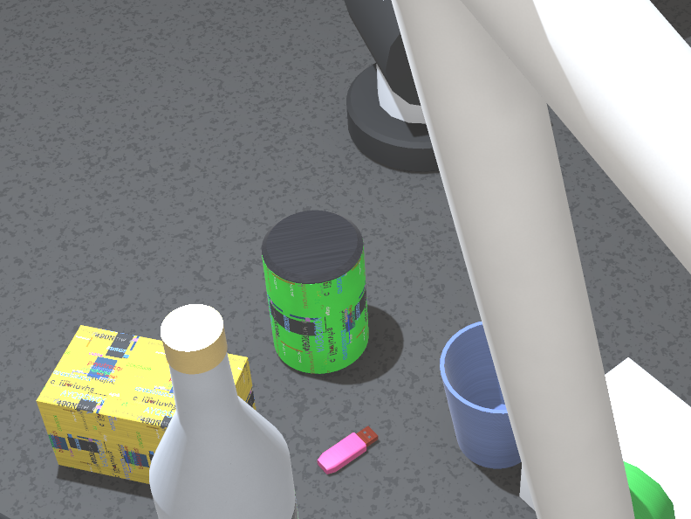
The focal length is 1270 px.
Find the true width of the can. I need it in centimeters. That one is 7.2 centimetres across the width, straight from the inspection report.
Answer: That's given as 7.2 centimetres.
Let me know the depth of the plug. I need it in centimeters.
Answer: That's 91.3 centimetres.
